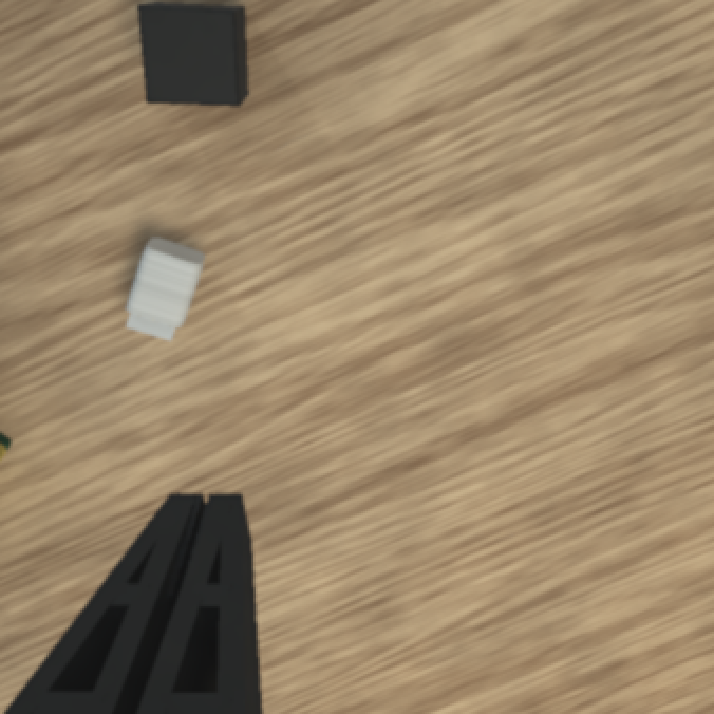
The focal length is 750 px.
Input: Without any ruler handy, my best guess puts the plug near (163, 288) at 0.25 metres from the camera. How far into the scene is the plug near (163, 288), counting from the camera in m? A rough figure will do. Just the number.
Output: 0.34
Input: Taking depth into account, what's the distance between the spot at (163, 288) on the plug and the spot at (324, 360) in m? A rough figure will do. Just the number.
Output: 0.08
